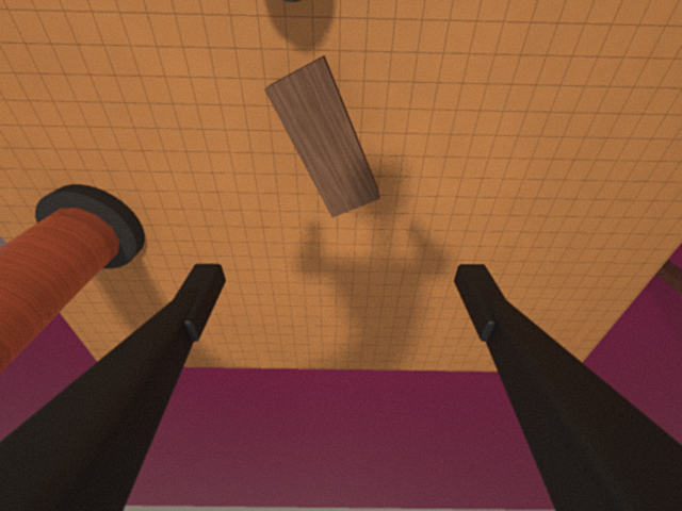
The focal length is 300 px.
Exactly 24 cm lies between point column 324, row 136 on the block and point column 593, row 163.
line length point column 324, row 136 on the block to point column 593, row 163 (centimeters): 24
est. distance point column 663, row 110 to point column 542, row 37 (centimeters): 12
